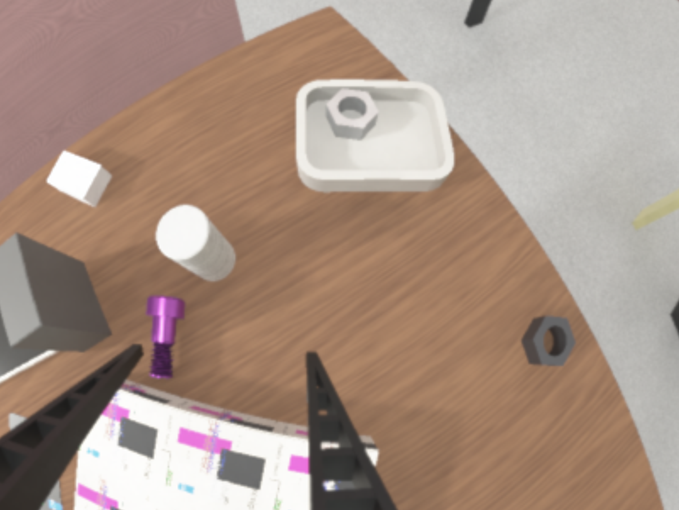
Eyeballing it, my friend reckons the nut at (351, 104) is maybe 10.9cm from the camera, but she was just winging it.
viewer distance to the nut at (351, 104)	25.9cm.
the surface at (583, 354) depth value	23.2cm.
